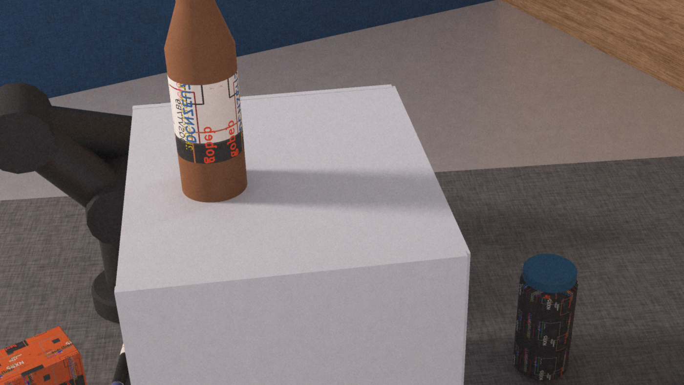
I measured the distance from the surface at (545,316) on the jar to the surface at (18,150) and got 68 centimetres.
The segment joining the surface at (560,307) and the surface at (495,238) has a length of 35.6 centimetres.
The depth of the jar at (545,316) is 118.4 centimetres.
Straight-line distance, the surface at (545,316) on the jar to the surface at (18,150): 68 centimetres.
